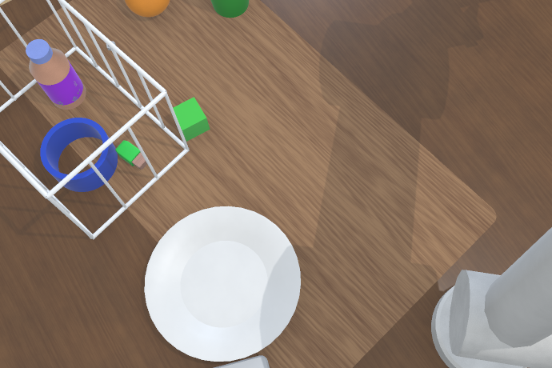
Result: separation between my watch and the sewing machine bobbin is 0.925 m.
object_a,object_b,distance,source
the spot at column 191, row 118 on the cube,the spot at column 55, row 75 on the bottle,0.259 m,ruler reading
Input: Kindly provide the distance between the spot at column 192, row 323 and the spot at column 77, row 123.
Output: 0.435 m
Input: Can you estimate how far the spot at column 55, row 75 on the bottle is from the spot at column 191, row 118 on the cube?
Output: 0.259 m
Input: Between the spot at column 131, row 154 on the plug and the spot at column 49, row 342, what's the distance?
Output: 0.369 m
